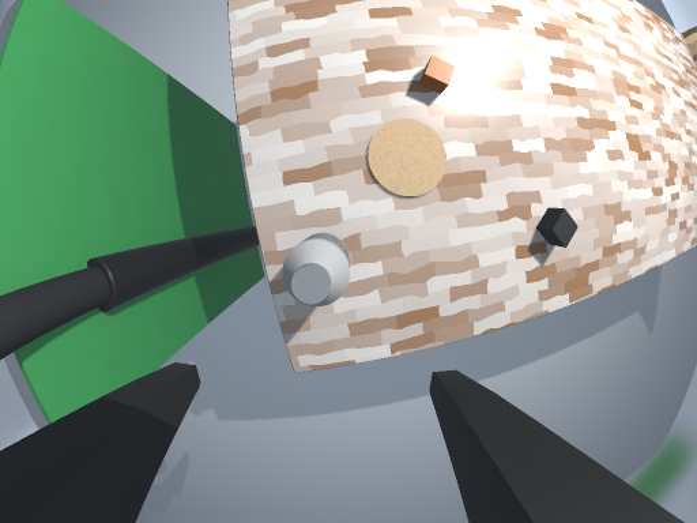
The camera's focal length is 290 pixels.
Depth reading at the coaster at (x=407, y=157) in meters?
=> 0.324 metres
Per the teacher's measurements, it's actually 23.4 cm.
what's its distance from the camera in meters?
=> 0.234 metres
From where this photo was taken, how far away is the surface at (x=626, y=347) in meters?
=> 1.035 metres
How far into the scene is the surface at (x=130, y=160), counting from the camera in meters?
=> 0.327 metres
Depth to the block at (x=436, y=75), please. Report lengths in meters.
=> 0.202 metres
